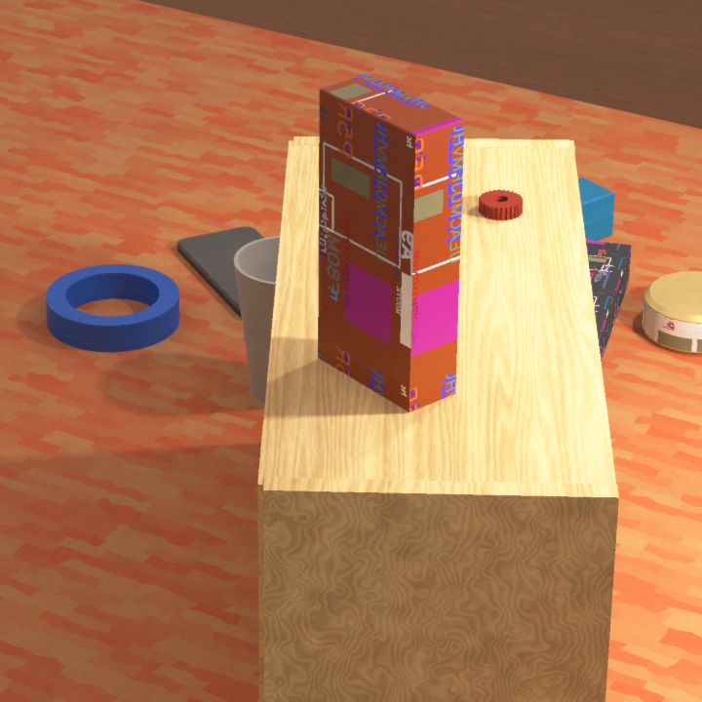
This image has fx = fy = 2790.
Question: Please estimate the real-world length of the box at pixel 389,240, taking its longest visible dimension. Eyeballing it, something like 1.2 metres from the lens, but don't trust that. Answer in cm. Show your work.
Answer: Depth ≈ 161.1 cm
Edge pixels: (382, 396), (392, 86)
Span in pixels = √((392 - 382)² + (396 - 86)²) = 310 px
Real span = depth × span in pixels / focal length = 161.1 × 310 / 2790 = 17.9 cm
